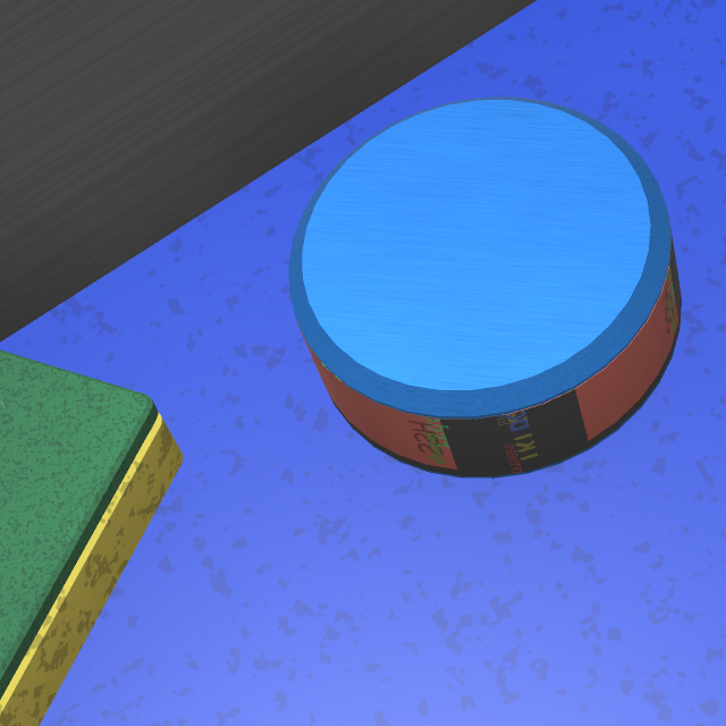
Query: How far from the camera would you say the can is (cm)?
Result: 47.2 cm
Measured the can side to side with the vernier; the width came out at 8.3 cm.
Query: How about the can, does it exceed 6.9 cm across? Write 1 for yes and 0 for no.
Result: 1
